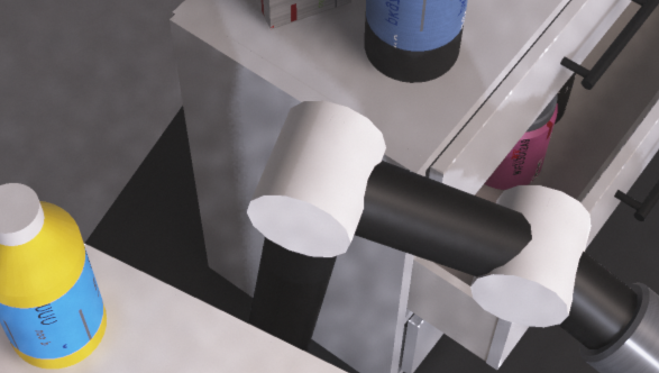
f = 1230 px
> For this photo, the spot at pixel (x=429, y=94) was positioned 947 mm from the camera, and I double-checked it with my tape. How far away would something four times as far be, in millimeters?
That would be 3788 mm.
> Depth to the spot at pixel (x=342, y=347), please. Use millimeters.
1259 mm from the camera.
